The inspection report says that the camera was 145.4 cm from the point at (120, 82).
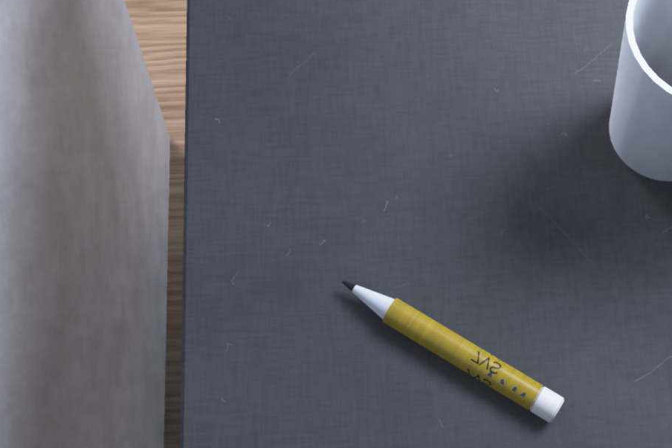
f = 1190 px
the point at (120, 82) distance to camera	145.4 cm
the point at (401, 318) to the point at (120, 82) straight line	86.5 cm
